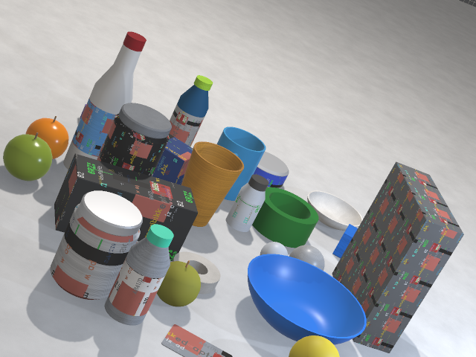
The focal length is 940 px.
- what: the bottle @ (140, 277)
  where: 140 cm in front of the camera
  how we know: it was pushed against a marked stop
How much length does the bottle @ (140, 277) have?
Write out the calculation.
Depth ≈ 140.0 cm, as given
Endpoints: (119, 321), (164, 227)
Size in pixels = √((164 - 119)² + (321 - 227)²) = 104 px
Real size = depth · size in pixels / focal length = 140.0 · 104 / 940 = 15.5 cm
